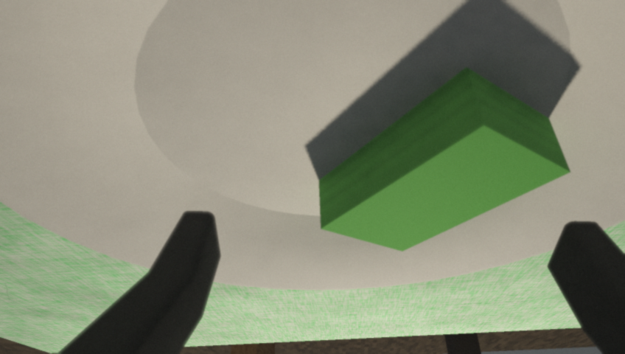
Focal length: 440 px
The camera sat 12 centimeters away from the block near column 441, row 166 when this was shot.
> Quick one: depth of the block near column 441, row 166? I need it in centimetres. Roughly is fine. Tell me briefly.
The distance between the lens and the block near column 441, row 166 is 12 centimeters.
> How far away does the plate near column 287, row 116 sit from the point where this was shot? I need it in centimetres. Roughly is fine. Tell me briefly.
In camera coordinates, the plate near column 287, row 116 has a depth of 13 centimeters.
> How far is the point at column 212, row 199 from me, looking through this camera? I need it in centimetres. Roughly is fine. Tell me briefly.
The point at column 212, row 199 is at a depth of 17 centimeters.
